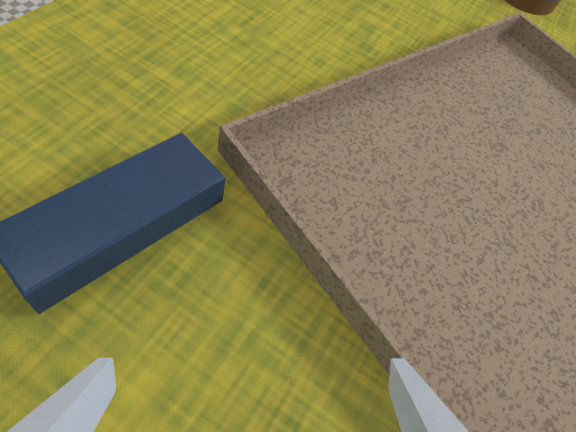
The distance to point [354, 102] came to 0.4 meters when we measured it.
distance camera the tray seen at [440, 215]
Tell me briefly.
The camera is 0.349 meters from the tray seen at [440, 215].
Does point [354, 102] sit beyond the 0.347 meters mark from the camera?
Yes.
